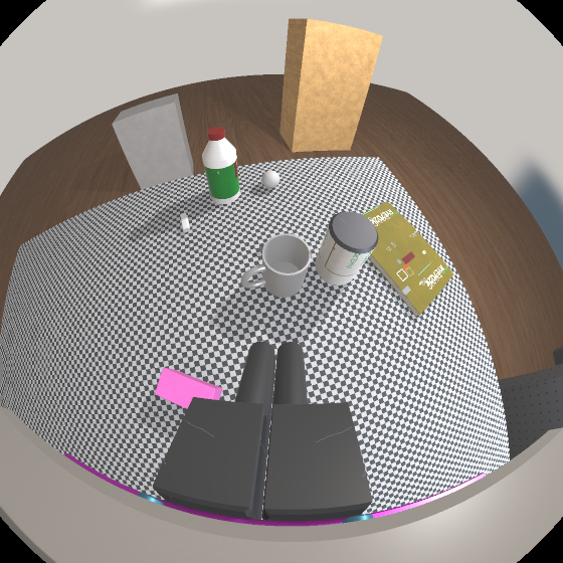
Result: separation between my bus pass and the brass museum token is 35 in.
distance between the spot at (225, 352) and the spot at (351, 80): 74 in.
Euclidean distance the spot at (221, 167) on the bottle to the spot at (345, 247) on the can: 10 in.
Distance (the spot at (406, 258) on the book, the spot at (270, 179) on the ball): 13 in.
